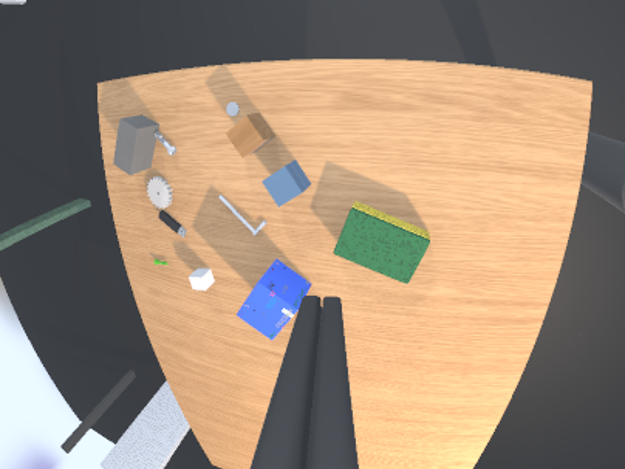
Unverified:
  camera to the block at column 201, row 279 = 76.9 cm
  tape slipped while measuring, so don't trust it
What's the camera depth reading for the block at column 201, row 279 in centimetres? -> 49.5 cm
